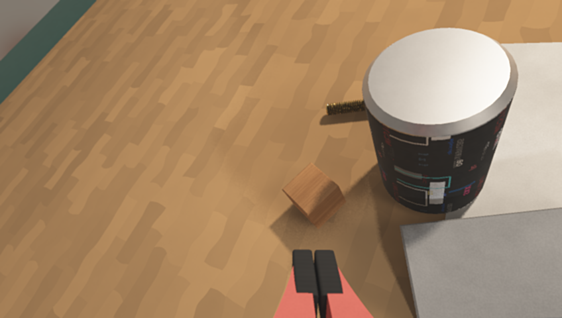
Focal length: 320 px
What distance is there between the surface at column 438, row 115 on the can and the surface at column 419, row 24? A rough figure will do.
The segment joining the surface at column 438, row 115 on the can and the surface at column 419, row 24 has a length of 23cm.
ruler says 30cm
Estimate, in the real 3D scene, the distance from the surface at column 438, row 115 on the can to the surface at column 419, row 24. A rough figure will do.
The vector from the surface at column 438, row 115 on the can to the surface at column 419, row 24 has a length of 30cm.
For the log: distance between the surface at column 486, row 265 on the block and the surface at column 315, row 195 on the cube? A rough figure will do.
The 3D distance between the surface at column 486, row 265 on the block and the surface at column 315, row 195 on the cube comes to 15cm.
